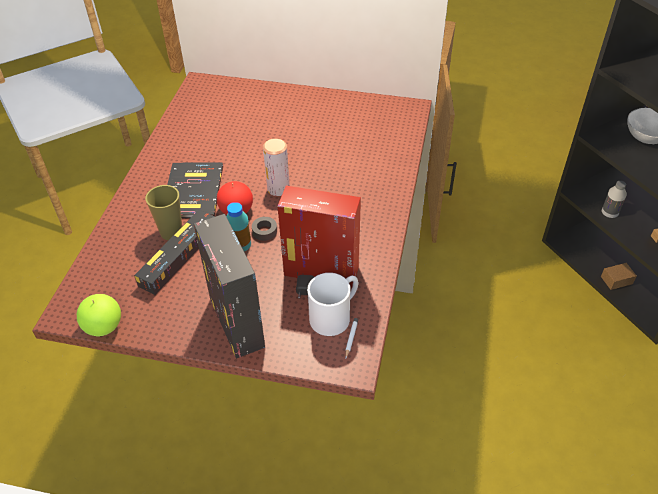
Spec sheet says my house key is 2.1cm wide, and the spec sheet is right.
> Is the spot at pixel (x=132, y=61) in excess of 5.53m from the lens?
no
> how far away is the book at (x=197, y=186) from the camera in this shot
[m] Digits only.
1.65
